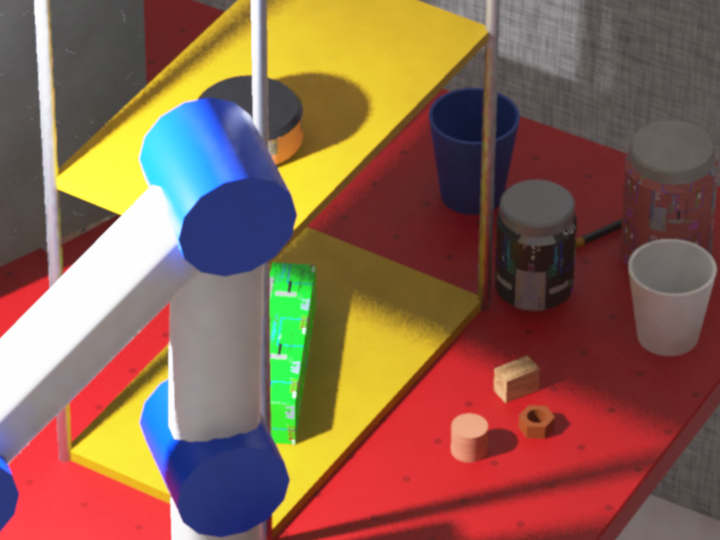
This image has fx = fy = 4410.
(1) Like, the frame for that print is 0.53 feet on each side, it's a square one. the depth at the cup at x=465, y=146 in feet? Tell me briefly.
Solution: Depth: 12.5 feet.
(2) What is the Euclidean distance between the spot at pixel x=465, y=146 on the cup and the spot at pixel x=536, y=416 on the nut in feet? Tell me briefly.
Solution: Looks like 0.9 feet.
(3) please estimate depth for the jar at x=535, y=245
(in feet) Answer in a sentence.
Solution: I'd say 12.2 feet.
